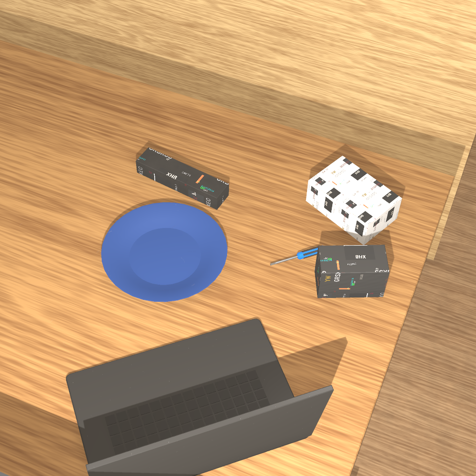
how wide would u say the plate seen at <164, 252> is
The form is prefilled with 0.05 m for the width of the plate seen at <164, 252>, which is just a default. approx. 0.23 m
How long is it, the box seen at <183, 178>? approx. 0.2 m
